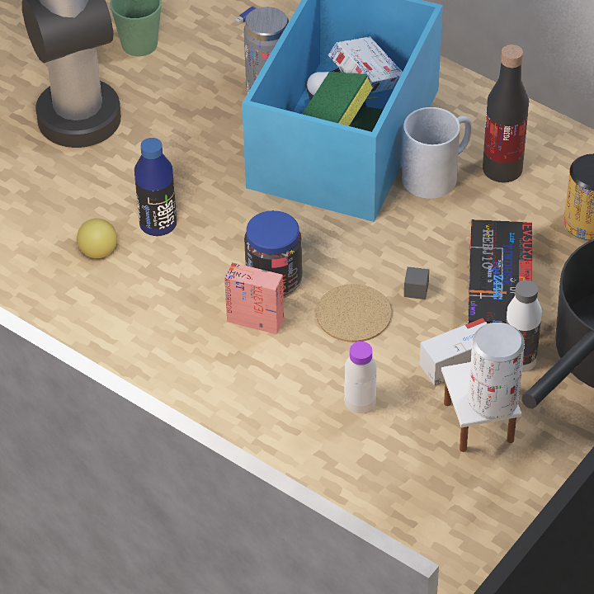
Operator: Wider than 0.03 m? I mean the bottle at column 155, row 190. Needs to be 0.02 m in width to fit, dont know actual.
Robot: Yes.
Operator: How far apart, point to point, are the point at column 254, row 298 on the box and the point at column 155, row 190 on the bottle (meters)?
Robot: 0.23 m.
